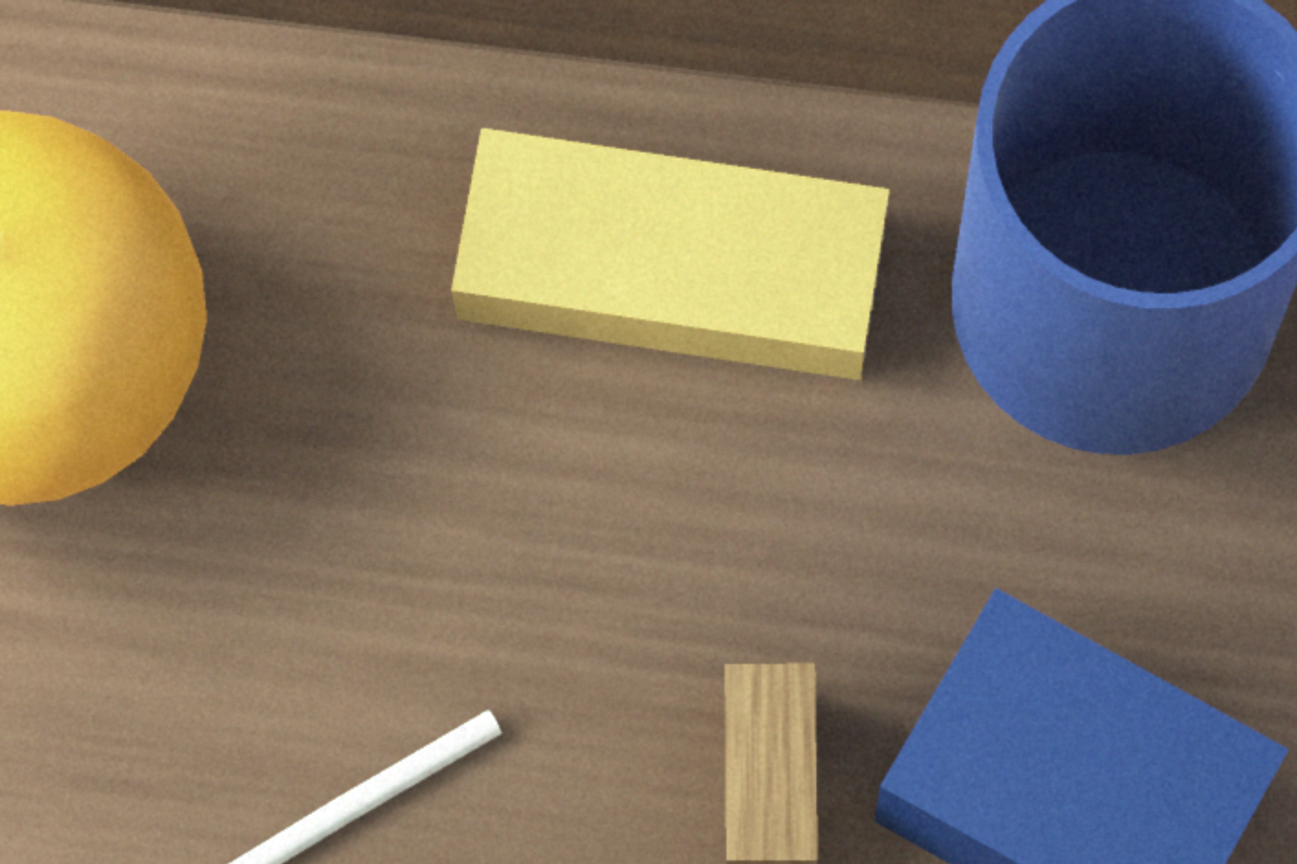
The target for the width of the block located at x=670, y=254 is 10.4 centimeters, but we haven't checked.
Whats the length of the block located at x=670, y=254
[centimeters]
close to 8.6 centimeters
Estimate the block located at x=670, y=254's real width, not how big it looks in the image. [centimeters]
Somewhere near 4 centimeters.
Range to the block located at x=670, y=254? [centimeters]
Depth: 84.1 centimeters.
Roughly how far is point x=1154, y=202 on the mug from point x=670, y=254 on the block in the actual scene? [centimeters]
Approximately 10.5 centimeters.
